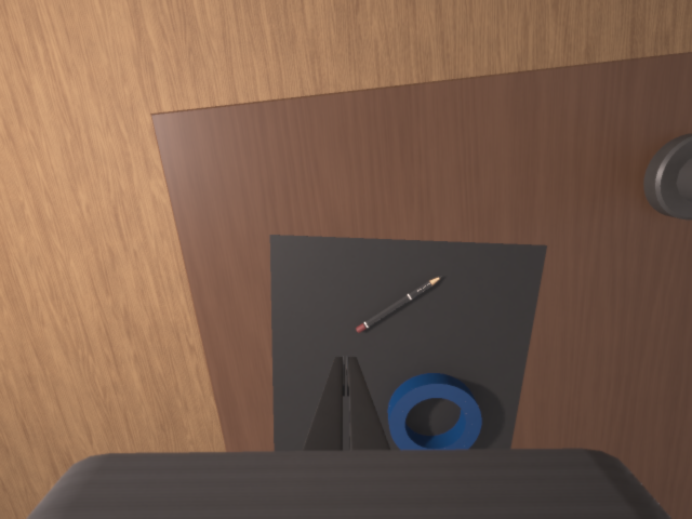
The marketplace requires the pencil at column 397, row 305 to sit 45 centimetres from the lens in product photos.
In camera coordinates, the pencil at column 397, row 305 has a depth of 46.9 centimetres.
